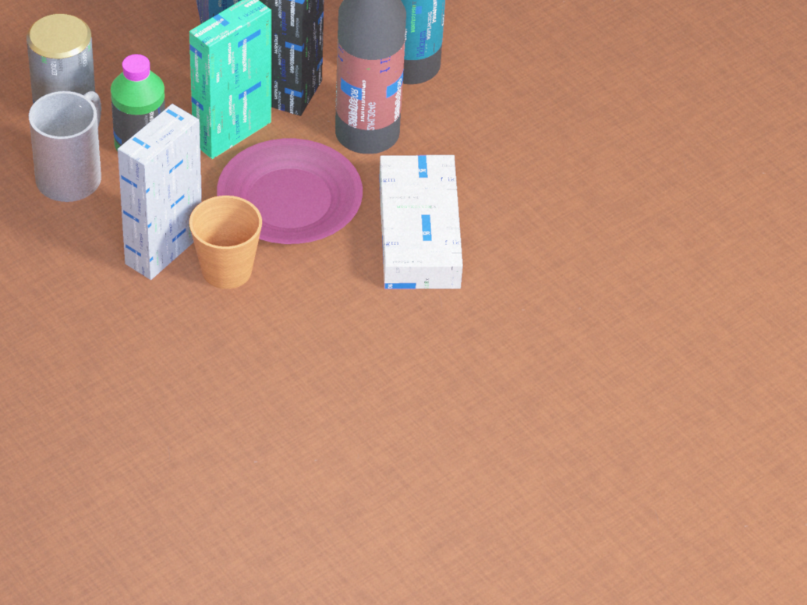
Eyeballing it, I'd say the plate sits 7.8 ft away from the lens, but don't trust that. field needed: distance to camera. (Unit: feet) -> 9.5
